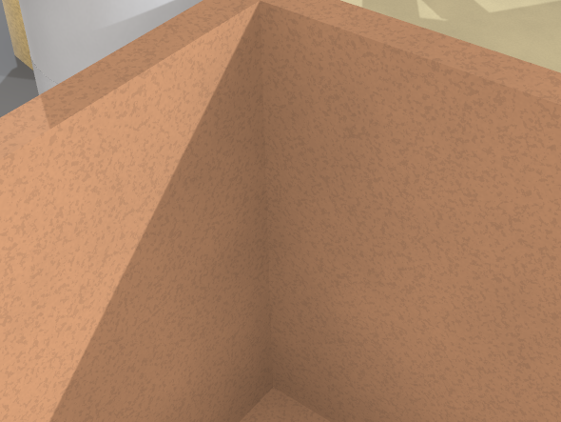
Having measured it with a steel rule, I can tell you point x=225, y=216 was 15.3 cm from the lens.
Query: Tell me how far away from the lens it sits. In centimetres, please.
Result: 15.3 cm.
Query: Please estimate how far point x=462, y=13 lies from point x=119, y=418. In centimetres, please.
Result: 22.2 cm.
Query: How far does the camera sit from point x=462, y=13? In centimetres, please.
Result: 32.5 cm.
